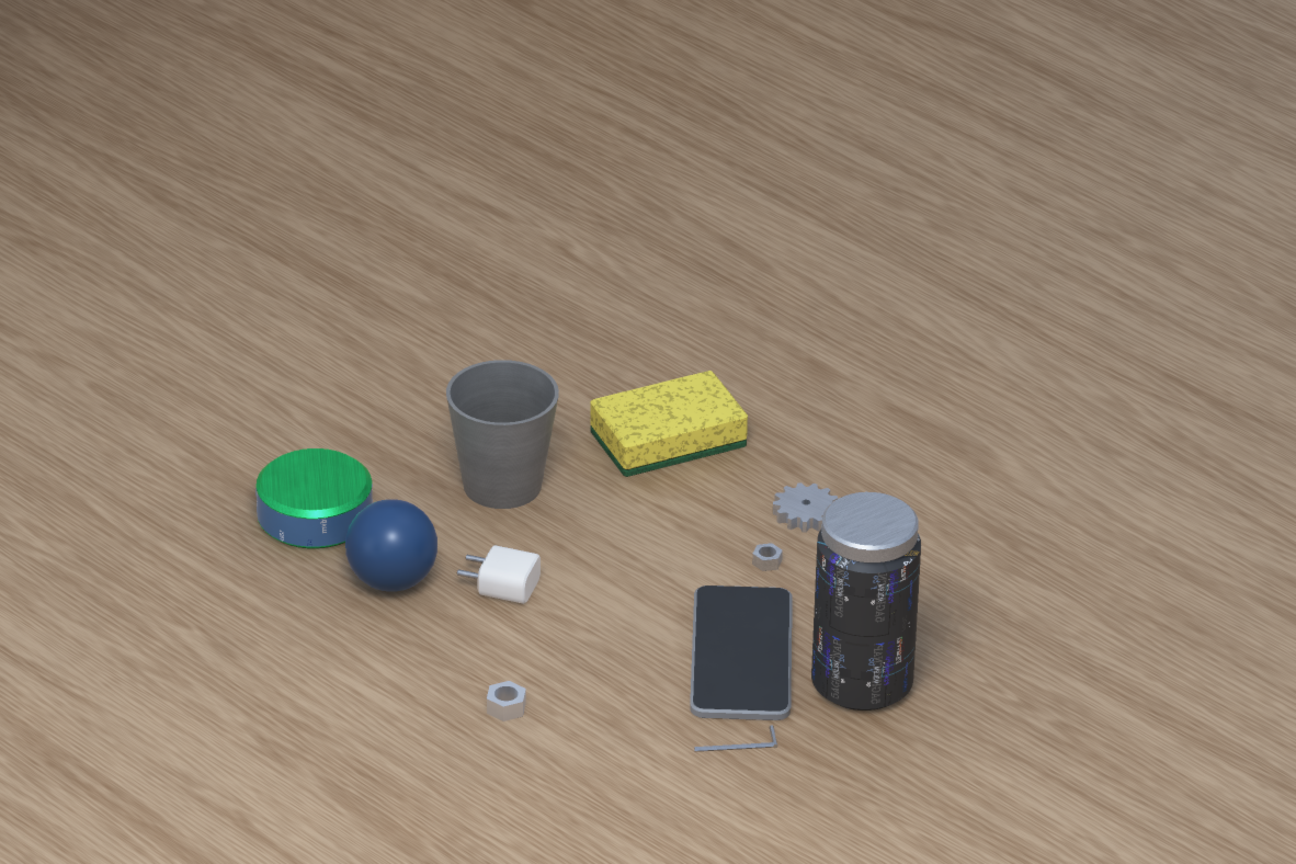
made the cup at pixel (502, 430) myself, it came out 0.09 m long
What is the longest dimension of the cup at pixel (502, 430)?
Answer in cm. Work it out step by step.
Actual size = 9.0 cm (as stated)
So the length is 9.0 cm.
